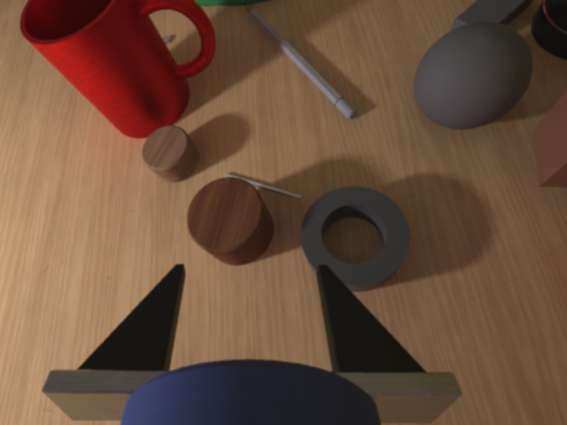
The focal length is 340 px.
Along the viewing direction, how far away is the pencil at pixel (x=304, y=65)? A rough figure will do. Approx. 24 centimeters.
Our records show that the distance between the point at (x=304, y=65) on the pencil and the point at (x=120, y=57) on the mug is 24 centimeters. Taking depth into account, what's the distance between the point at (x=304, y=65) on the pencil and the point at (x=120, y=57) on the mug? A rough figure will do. 24 centimeters.
